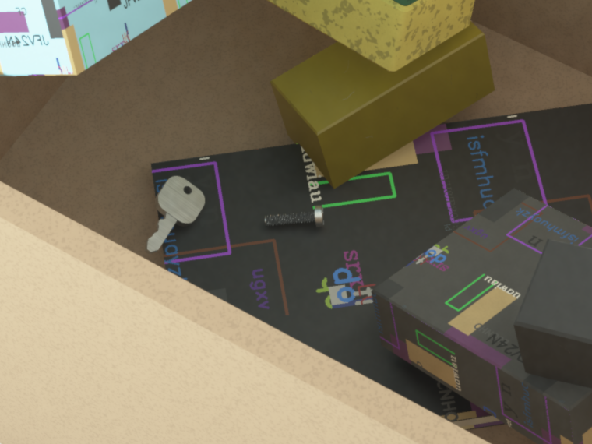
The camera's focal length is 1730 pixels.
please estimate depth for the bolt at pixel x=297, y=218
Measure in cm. 74.7cm from the camera.
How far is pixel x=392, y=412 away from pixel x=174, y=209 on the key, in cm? Roughly 28cm in a straight line.
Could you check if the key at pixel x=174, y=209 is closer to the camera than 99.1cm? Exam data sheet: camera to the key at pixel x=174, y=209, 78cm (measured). yes
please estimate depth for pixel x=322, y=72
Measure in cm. 78.7cm from the camera.
